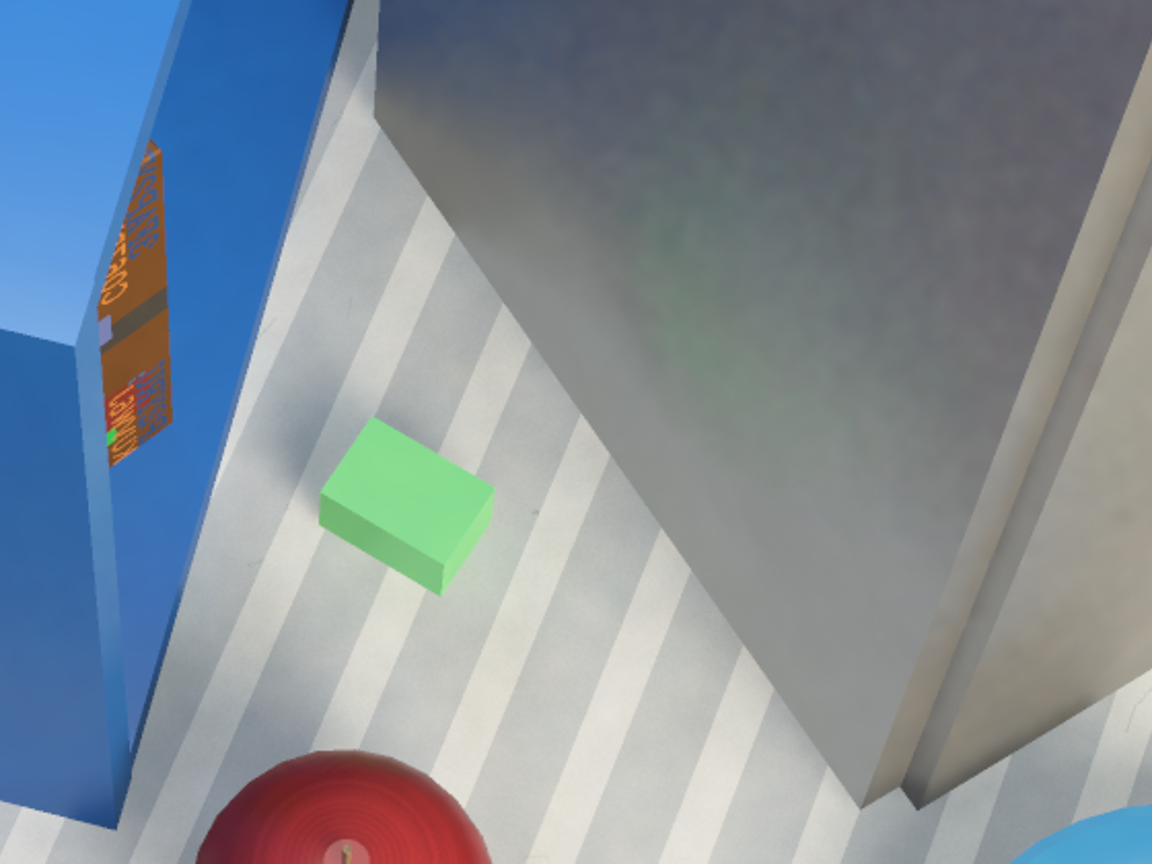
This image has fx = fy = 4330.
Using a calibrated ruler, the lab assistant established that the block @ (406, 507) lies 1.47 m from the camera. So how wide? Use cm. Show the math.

Depth = 147.0 cm (from the question)
Edges: (338, 466), (474, 546)
Size in pixels = √((474 − 338)² + (546 − 466)²) = 158 px
Physical size = depth × size in pixels / focal length = 147.0 × 158 / 4330 = 5.4 cm
